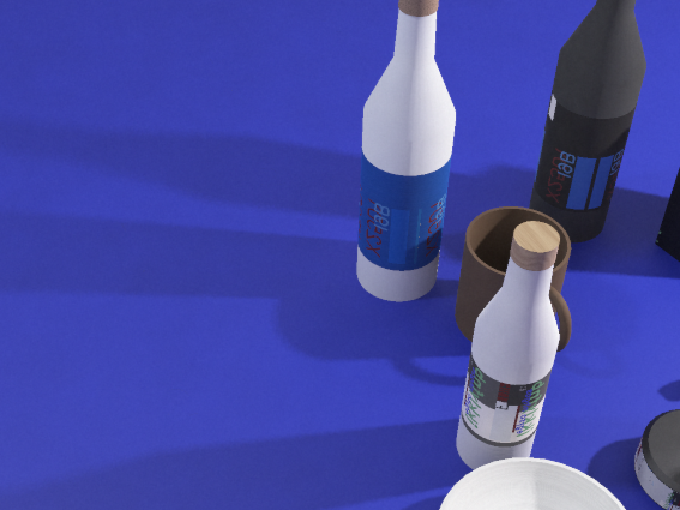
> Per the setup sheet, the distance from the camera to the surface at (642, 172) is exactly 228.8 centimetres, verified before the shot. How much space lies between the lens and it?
228.8 centimetres
